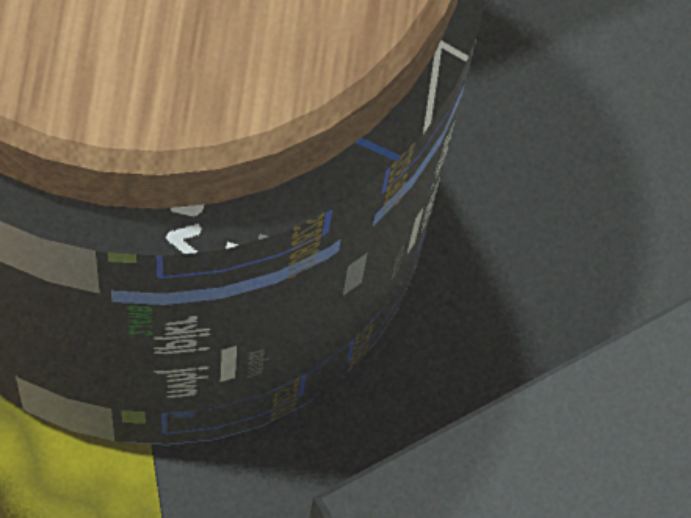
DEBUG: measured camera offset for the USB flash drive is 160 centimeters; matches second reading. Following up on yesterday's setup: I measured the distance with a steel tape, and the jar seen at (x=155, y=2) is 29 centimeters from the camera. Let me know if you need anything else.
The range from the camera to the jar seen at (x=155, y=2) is 29 centimeters.
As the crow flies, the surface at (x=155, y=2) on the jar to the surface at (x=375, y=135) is 3 centimeters.
